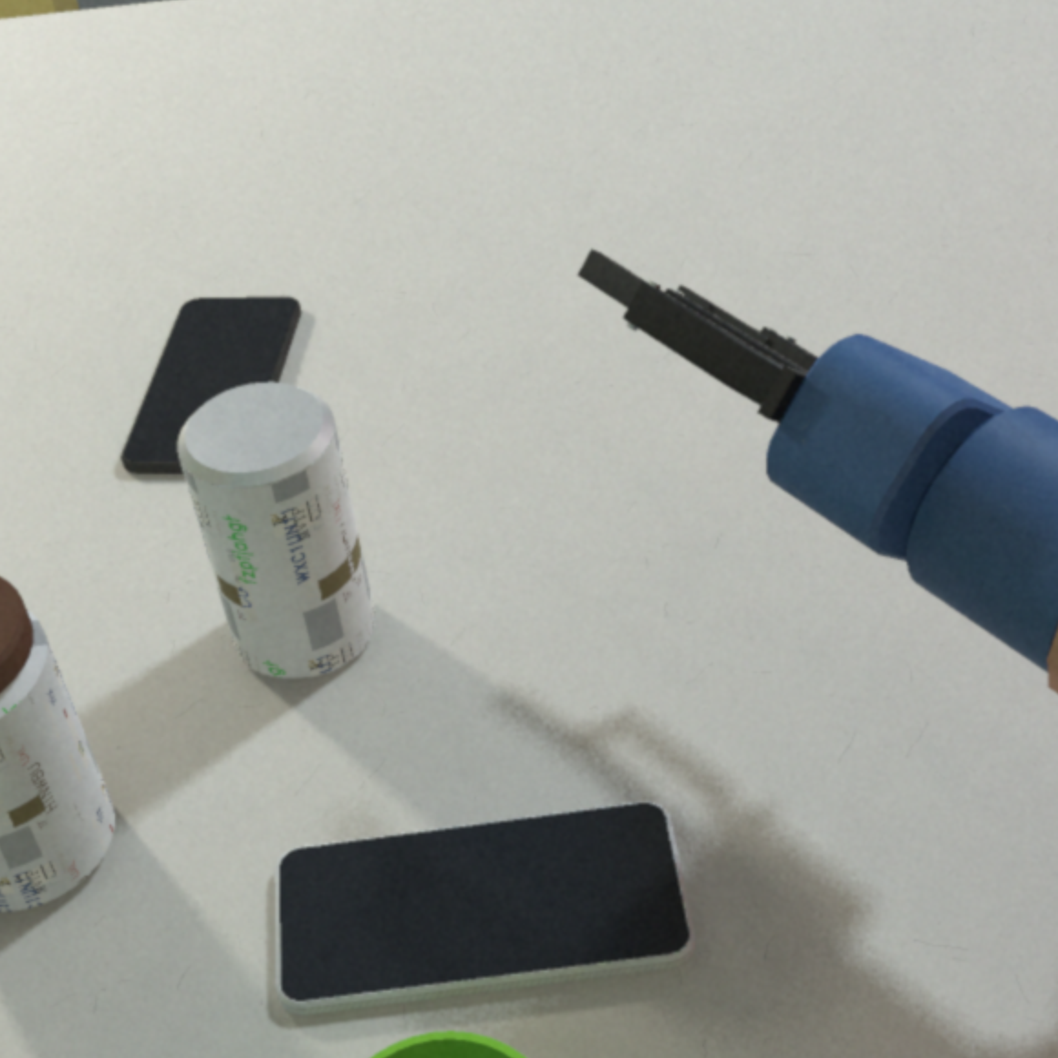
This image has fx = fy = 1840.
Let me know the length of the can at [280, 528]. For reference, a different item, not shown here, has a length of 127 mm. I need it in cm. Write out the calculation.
Distance from the camera: about 79.1 cm
Edges: (245, 385), (308, 677)
Apparent span = sqrt((308 - 245)^2 + (677 - 385)^2) = 299 px
True span = distance from the camera * apparent span / focal length = 79.1 * 299 / 1840 = 12.9 cm
